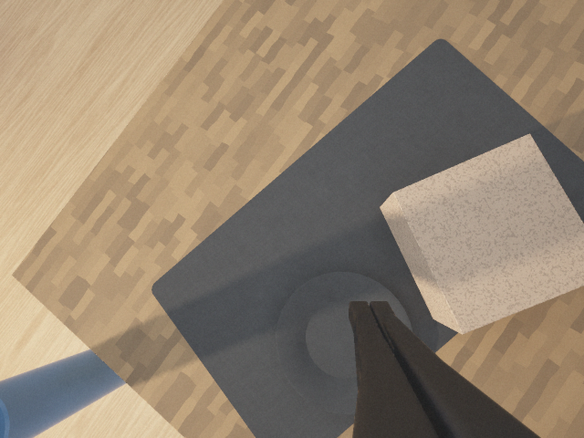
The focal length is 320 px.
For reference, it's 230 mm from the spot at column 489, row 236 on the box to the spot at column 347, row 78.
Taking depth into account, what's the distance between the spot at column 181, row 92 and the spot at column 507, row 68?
From the spot at column 181, row 92 to the spot at column 507, row 68 it is 375 mm.

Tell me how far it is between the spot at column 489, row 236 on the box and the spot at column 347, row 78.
The Euclidean distance from the spot at column 489, row 236 on the box to the spot at column 347, row 78 measures 230 mm.

